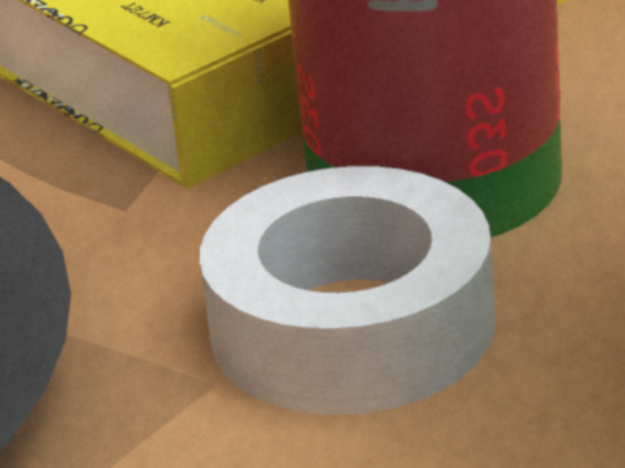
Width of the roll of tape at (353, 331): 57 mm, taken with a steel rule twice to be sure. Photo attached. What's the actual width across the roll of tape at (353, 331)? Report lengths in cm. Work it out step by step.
True size = 5.7 cm (from the question)
No estimate is needed, so the answer is 5.7 cm.
